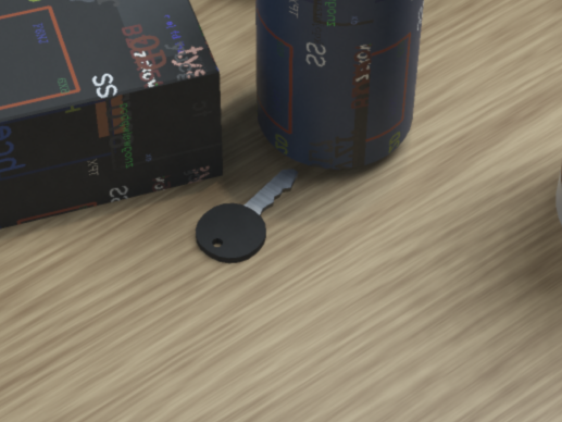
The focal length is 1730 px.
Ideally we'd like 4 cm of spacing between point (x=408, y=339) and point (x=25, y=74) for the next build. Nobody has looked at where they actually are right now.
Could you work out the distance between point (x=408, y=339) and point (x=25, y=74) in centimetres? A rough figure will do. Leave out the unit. 16
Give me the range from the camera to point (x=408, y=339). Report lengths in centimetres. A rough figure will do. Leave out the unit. 61
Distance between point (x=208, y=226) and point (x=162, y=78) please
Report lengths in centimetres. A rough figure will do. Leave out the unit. 6
